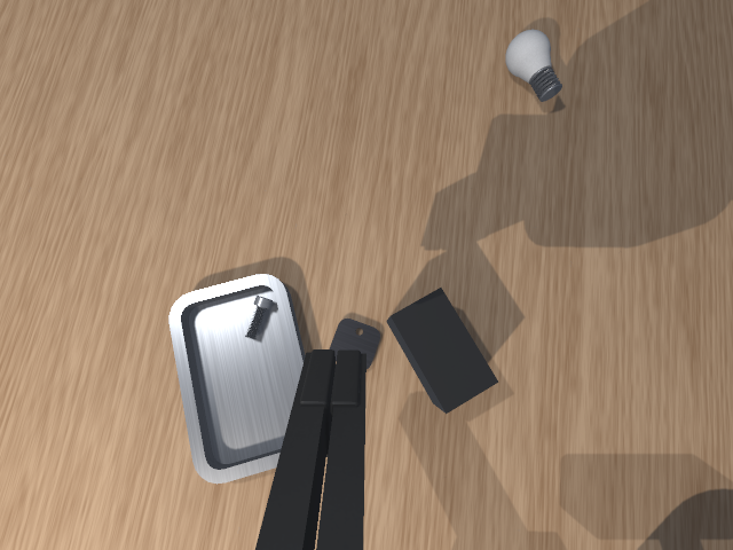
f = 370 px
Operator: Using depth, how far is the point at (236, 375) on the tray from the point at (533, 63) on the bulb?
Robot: 24.4 cm
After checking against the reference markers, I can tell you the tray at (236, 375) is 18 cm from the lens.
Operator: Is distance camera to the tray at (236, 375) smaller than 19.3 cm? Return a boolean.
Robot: True
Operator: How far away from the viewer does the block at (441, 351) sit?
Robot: 15.6 cm
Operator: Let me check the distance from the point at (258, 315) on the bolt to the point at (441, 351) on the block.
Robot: 8.8 cm
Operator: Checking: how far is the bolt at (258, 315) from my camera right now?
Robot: 18 cm
